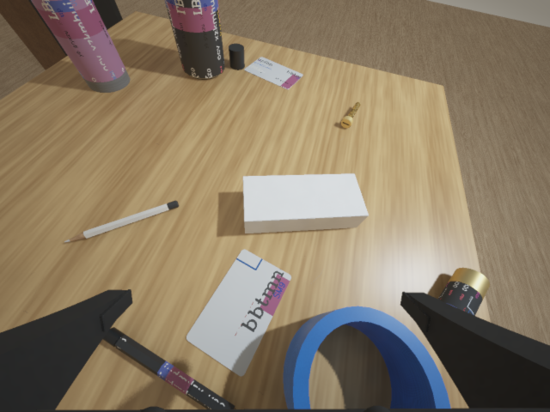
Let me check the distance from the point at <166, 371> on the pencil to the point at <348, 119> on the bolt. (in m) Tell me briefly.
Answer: About 0.332 m apart.
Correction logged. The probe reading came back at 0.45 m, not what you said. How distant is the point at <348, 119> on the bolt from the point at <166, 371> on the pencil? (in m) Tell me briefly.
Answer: 0.45 m
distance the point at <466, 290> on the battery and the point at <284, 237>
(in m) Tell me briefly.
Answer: 0.222 m
